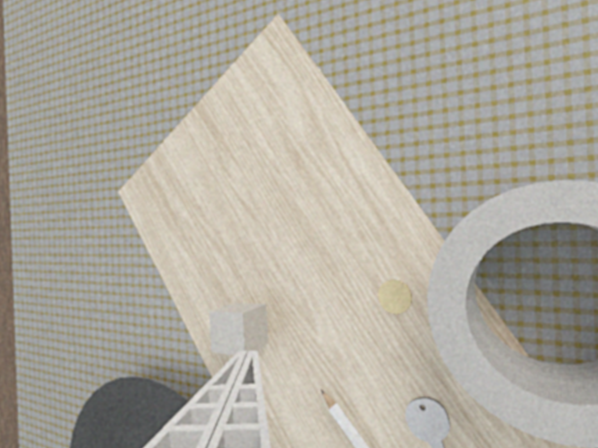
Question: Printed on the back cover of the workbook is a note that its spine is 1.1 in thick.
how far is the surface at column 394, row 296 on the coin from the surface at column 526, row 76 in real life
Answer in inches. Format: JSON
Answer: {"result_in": 5.6}

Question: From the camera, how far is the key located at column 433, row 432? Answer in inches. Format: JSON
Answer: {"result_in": 9.2}

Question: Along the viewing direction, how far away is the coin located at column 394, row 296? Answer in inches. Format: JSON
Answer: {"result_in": 9.6}

